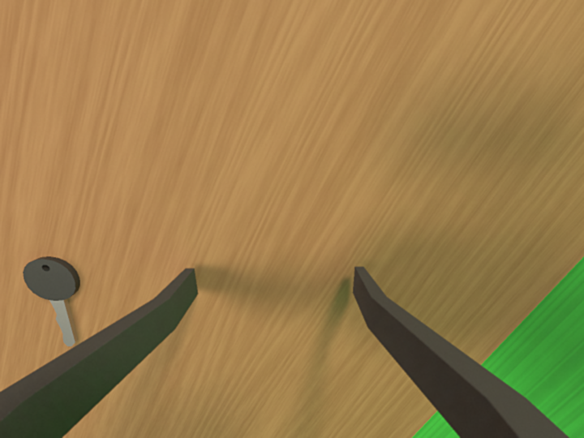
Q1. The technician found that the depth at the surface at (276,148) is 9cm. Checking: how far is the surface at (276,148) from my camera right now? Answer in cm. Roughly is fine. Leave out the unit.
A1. 9

